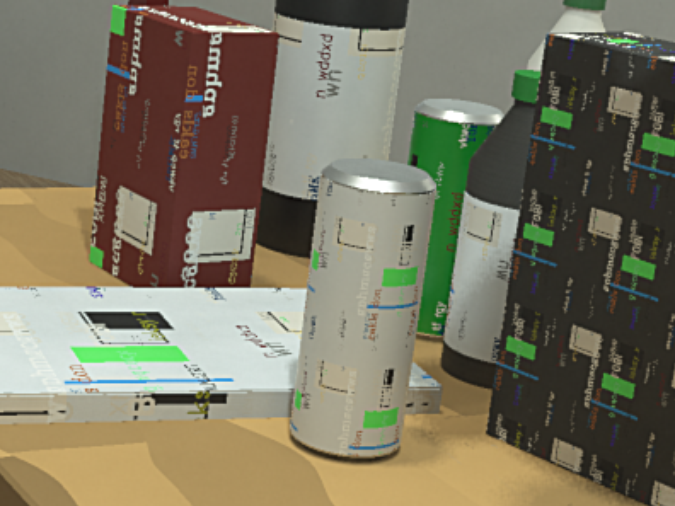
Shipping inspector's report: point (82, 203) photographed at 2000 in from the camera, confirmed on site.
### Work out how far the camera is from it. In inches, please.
I think there's been a mix-up: it looks like 46.5 in, not 2000 in.

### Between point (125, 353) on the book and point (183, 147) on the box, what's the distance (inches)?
Around 6.1 in.

